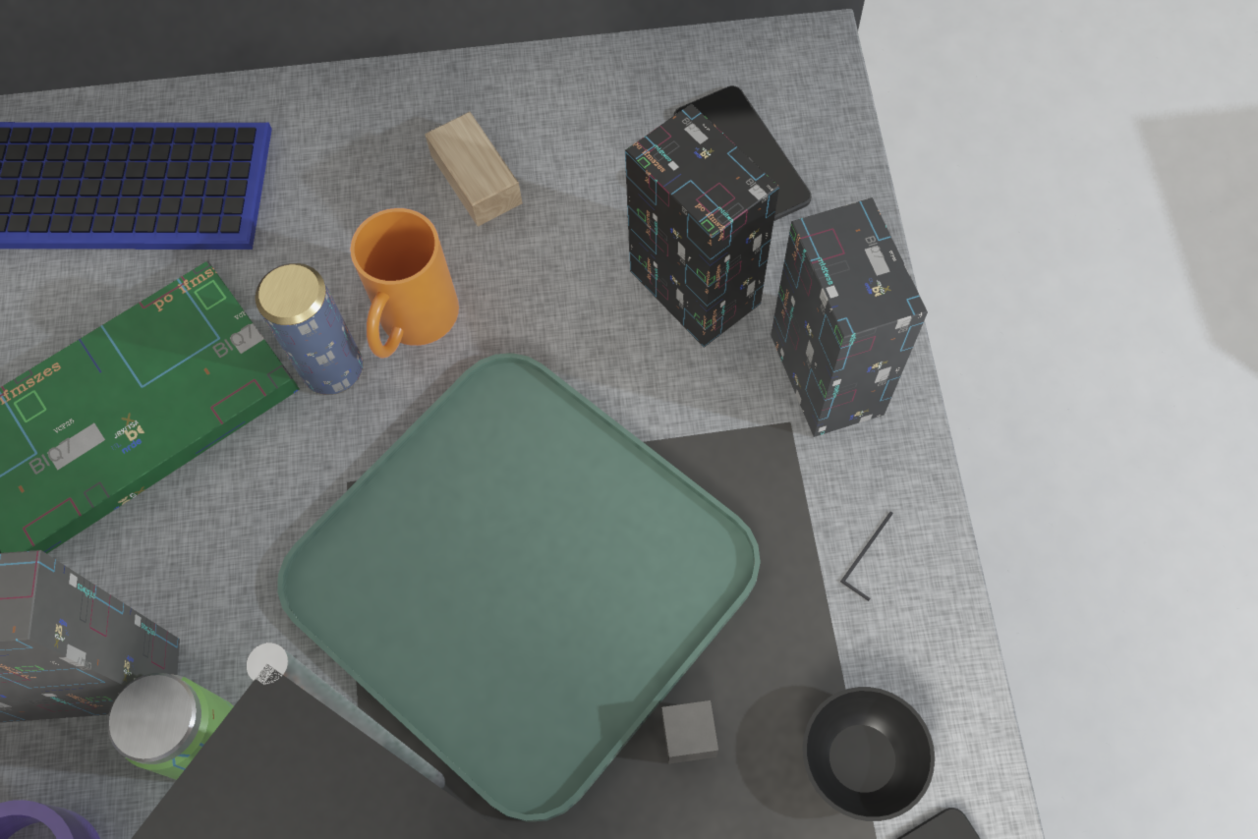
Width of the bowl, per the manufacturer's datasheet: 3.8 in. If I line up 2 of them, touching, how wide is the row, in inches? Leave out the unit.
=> 7.6
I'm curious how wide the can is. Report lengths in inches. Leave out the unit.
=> 2.1
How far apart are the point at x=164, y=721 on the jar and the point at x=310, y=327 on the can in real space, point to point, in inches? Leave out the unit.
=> 12.2
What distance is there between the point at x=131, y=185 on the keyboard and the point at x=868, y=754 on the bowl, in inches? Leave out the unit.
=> 32.6
